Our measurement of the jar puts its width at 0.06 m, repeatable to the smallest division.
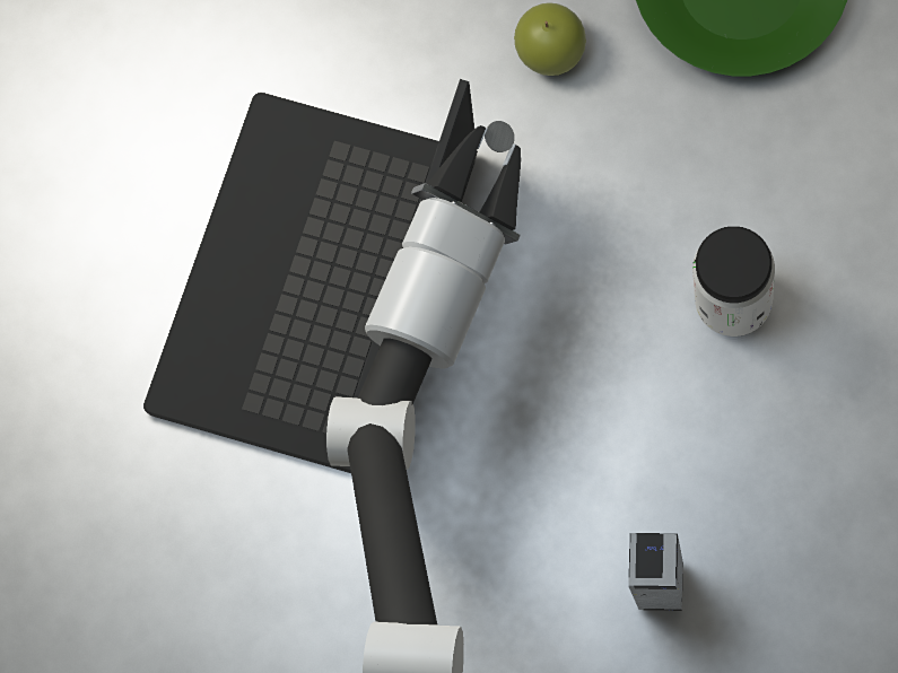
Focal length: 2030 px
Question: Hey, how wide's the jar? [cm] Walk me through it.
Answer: Real size = 6.0 cm (given)
No estimate is needed, so the answer is 6.0 cm.
